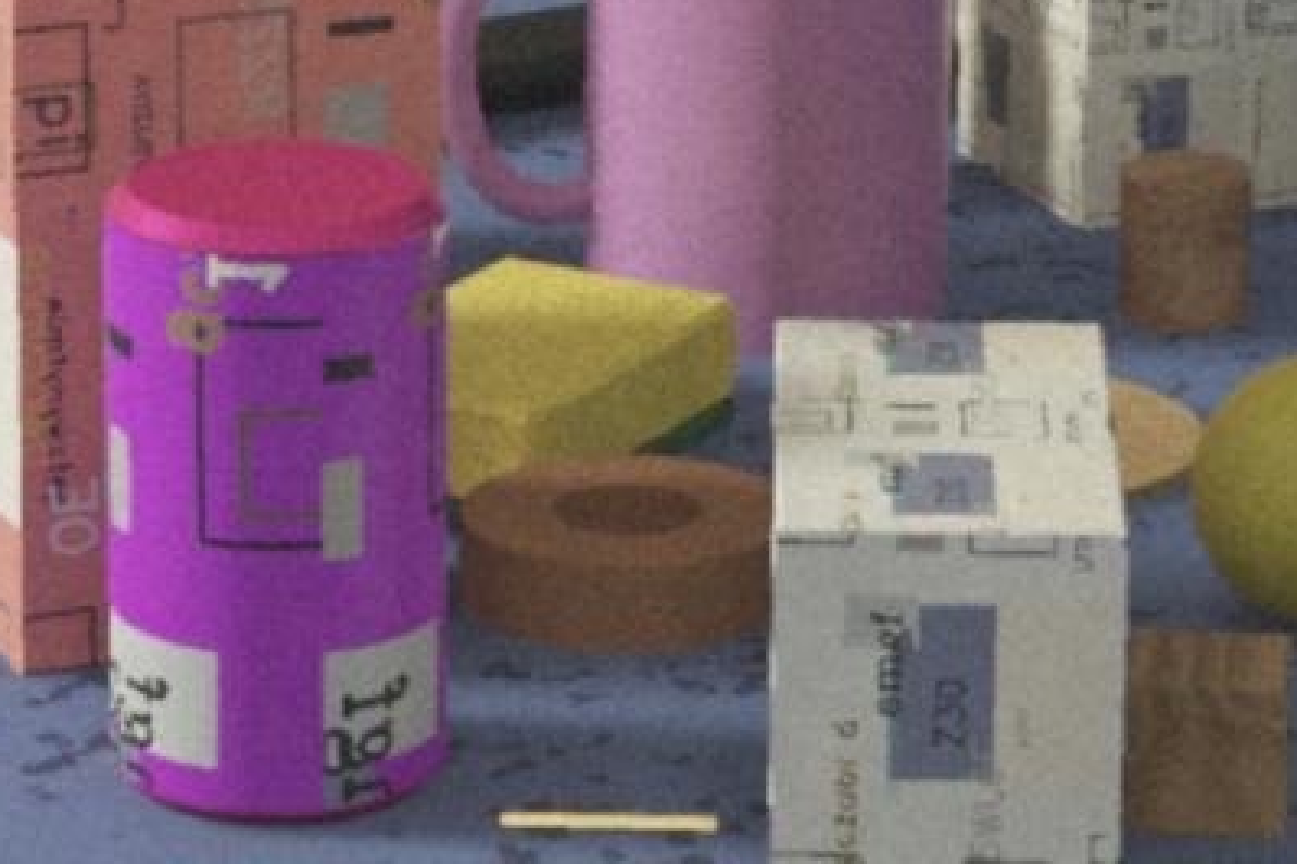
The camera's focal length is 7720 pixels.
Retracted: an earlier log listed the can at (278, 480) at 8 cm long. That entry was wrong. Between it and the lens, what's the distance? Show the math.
Real span ≈ 13.3 cm
Opposite edges: (275, 141), (275, 826)
Span in pixels = 826 - 141 = 685 px
Depth = focal length * real span / span in pixels = 7720 * 13.3 / 685 = 149.9 cm
